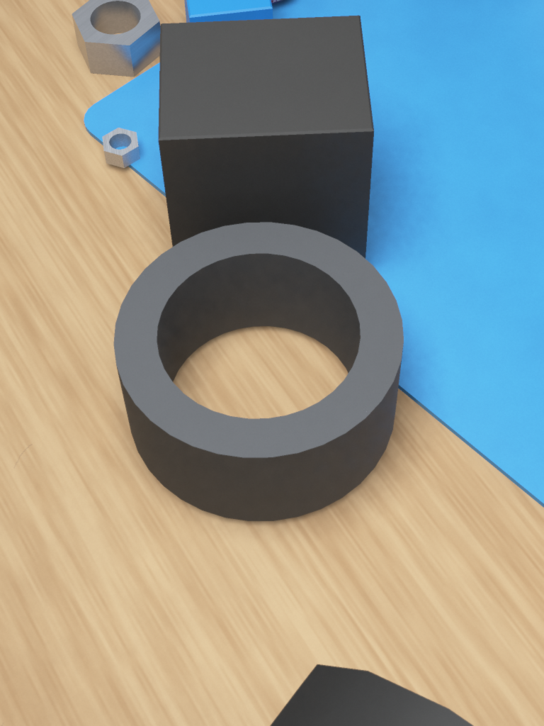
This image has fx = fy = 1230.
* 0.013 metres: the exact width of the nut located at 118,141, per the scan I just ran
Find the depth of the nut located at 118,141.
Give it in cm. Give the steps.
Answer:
Actual span = 1.3 cm (your figure)
Edges: (104, 150), (137, 145)
Span in pixels = sqrt((137 - 104)^2 + (150 - 145)^2) = 33 px
Depth = focal length * actual span / span in pixels = 1230 * 1.3 / 33 = 48.5 cm
